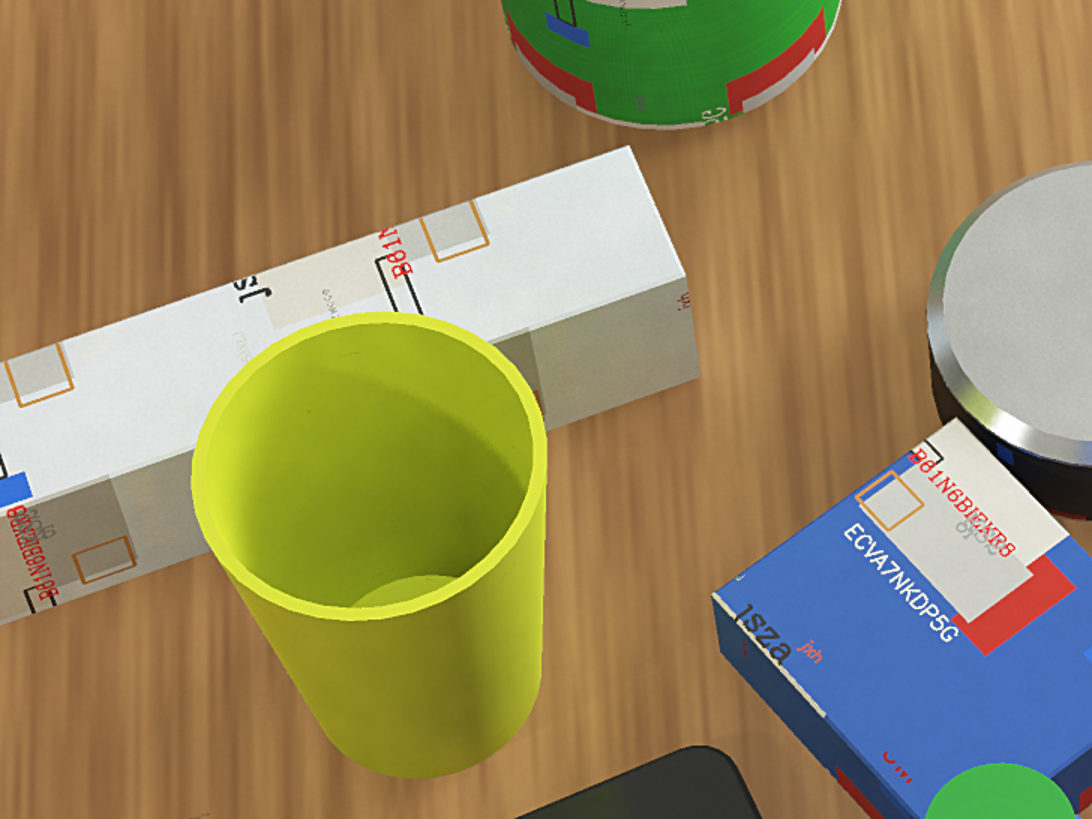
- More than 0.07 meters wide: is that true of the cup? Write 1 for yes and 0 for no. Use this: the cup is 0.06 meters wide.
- 0
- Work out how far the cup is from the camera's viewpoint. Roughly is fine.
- In camera coordinates, the cup has a depth of 0.95 meters.
